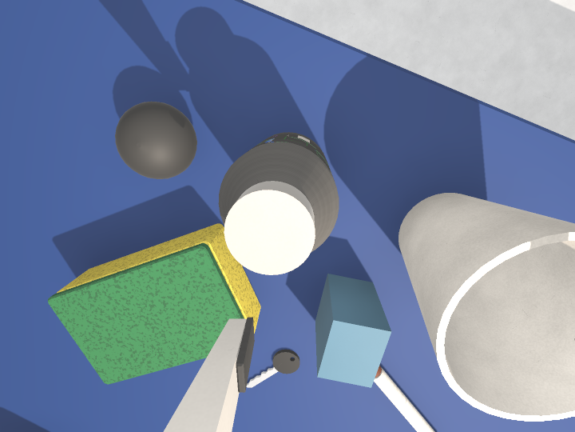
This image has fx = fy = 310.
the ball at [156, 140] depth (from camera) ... 15.8 cm
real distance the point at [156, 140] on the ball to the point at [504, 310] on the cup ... 20.7 cm
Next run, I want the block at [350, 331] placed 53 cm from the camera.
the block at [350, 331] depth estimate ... 17.4 cm
